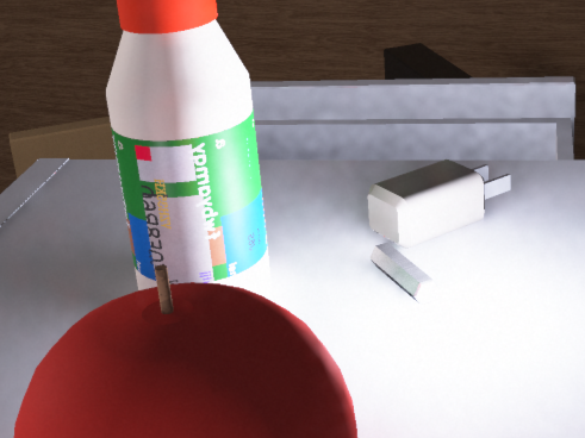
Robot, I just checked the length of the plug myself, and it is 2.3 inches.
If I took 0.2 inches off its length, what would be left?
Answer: That comes to 2.1 inches.
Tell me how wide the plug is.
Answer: 1 inch
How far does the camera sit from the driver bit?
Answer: That's 14 inches.
